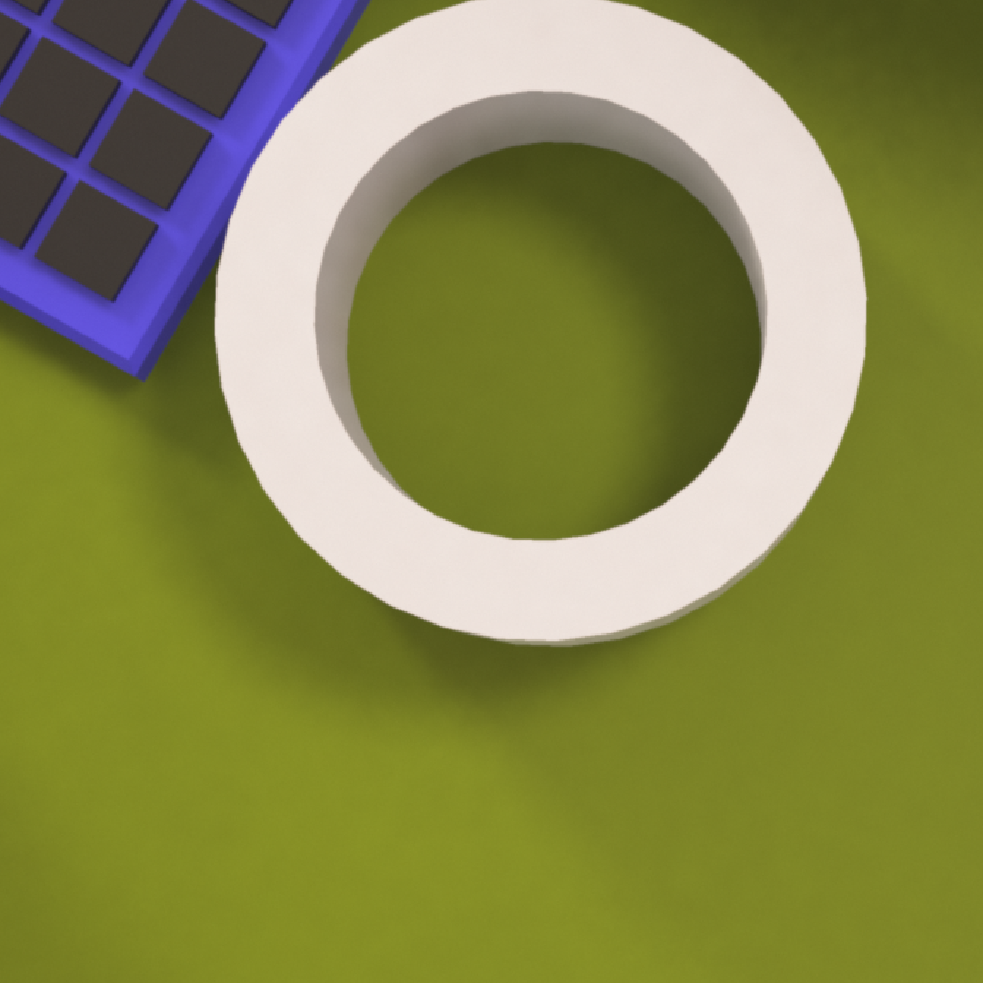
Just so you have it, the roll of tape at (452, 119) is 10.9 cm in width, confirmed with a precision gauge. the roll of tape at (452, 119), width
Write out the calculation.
Actual size = 10.9 cm (as stated)
So the width is 10.9 cm.
